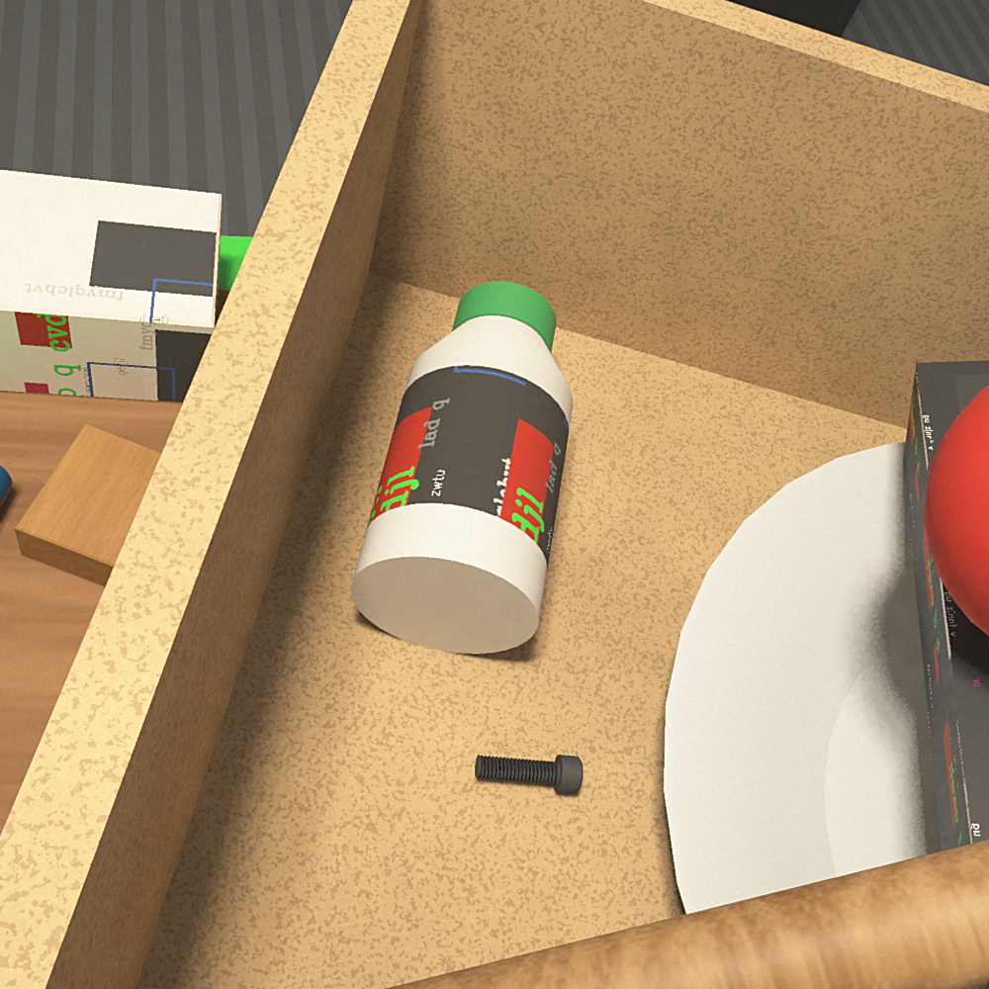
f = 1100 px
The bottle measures 45 mm across.
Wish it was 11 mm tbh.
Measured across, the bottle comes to 45 mm.
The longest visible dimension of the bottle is 106 mm.
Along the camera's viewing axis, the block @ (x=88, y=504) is 277 mm out.
